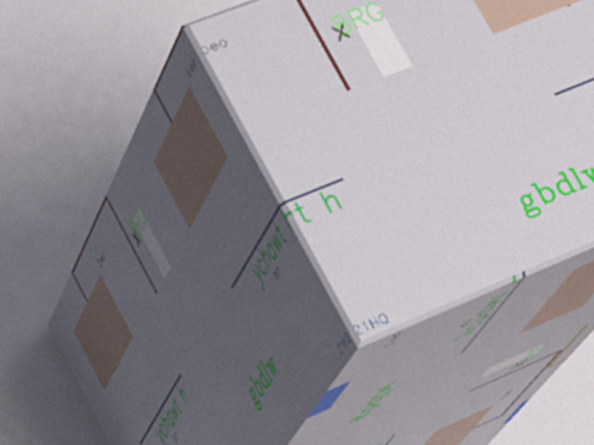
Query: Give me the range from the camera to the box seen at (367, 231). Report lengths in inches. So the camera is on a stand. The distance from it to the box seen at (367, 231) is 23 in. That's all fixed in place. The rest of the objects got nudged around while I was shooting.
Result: 23 in
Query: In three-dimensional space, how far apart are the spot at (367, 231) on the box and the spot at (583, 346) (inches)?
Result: 8.5 in
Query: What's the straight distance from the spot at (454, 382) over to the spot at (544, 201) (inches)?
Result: 2.9 in
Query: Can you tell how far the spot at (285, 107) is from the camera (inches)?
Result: 23.3 in
